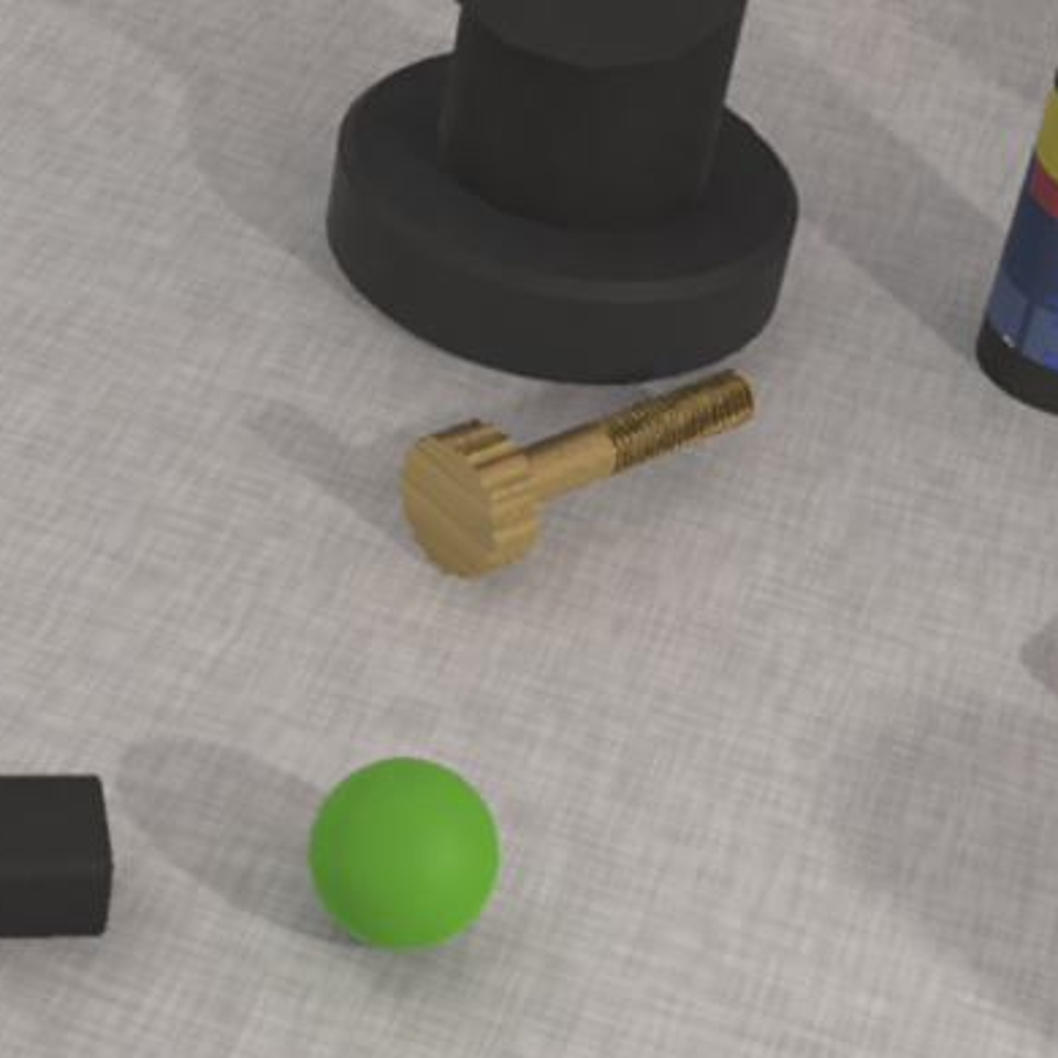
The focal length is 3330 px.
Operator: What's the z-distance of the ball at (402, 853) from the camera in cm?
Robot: 72.1cm
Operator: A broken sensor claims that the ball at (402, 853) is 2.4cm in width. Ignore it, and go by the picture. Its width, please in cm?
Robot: 4.2cm
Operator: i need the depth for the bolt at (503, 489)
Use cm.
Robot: 83.6cm
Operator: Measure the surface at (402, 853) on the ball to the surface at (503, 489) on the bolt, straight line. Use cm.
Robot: 14.2cm
